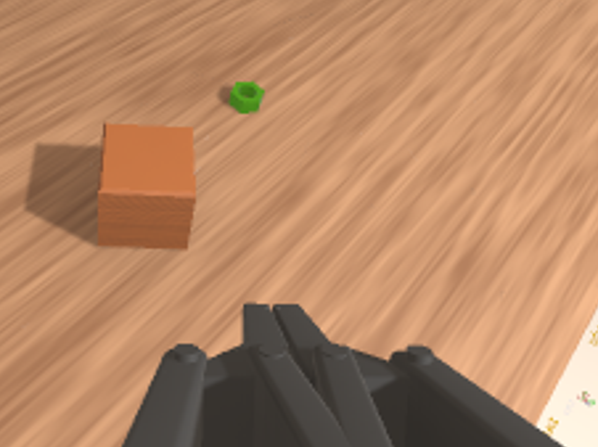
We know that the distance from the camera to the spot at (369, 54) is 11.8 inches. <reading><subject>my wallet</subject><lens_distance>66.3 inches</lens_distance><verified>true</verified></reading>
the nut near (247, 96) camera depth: 10.5 inches
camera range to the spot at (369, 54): 11.8 inches
